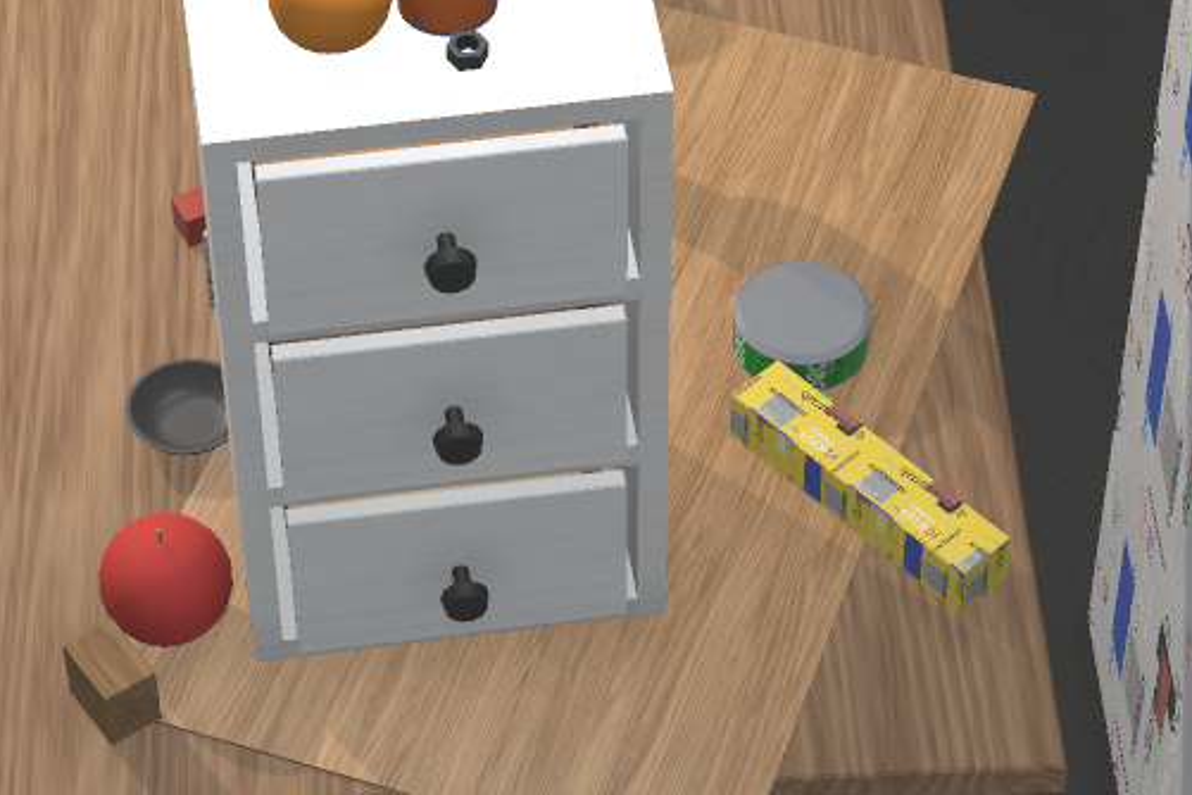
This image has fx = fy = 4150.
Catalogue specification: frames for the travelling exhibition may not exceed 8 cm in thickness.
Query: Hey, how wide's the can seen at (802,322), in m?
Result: approx. 0.08 m
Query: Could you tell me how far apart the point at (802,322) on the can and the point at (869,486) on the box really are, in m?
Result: approx. 0.14 m
